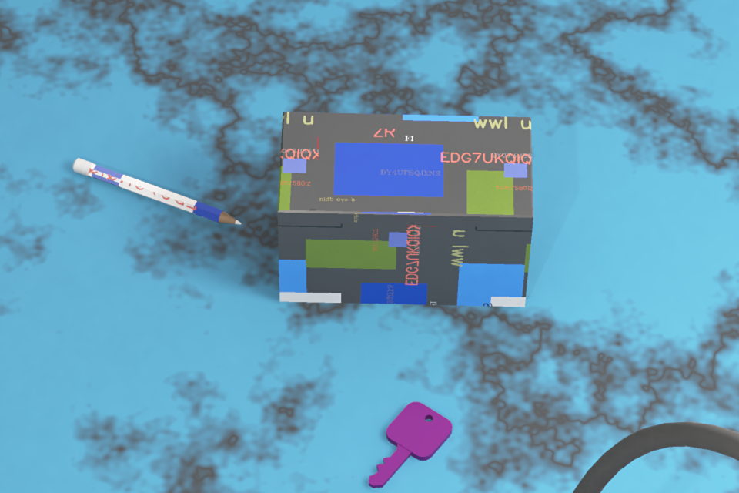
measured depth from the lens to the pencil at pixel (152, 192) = 1291 millimeters
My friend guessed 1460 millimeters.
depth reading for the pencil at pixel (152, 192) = 1291 millimeters
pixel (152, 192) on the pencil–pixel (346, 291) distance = 117 millimeters
